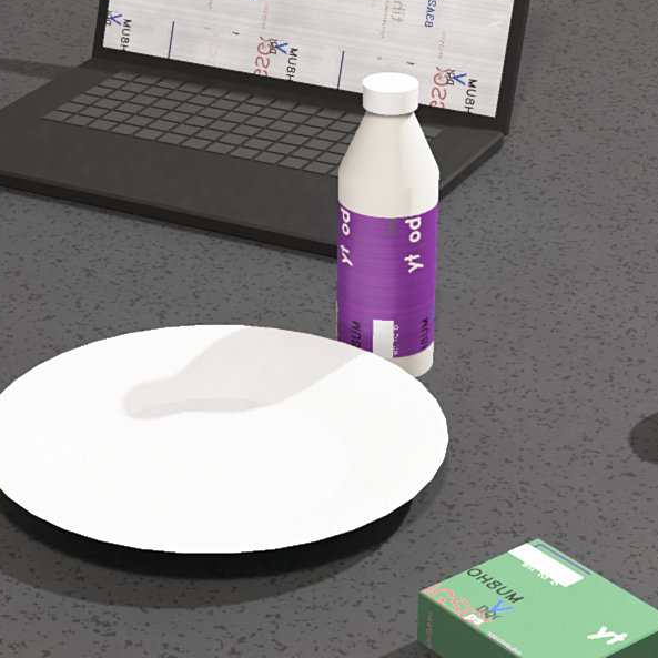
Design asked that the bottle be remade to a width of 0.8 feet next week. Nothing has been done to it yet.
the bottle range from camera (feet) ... 4.1
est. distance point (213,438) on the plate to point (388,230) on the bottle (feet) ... 0.5
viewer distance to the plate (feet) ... 4
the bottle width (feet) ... 0.2
